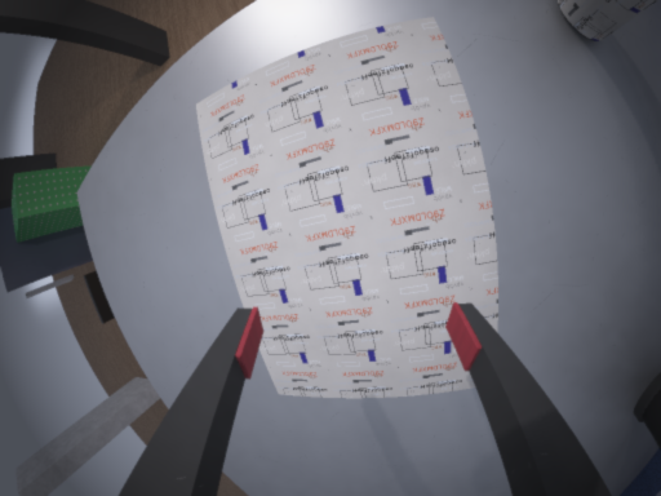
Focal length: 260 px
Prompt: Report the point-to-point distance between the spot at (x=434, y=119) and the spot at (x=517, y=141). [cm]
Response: 6 cm

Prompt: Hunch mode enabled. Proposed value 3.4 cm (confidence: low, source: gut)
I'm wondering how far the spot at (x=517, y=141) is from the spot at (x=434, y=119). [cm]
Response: 6 cm

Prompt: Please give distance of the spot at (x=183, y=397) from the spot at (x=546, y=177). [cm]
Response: 23 cm

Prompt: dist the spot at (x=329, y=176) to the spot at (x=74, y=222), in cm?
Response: 188.4 cm

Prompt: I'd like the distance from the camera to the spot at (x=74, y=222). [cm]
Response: 106.6 cm

